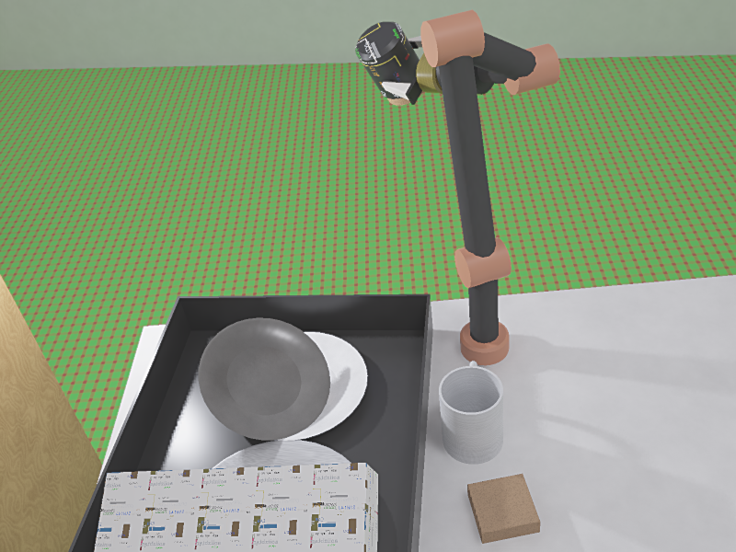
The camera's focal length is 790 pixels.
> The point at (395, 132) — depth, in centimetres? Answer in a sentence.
The scene depth at the point at (395, 132) is 313.5cm.
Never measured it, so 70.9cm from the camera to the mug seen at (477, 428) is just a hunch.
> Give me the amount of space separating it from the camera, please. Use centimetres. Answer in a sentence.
Relative to the camera, the mug seen at (477, 428) sits at a depth of 99.7cm.
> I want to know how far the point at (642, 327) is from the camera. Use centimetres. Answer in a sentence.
Seen from the camera, the point at (642, 327) lies at a depth of 119.7cm.
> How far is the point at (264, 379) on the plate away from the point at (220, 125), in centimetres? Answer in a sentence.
A string stretched from the point at (264, 379) on the plate to the point at (220, 125) would measure 238.3cm.
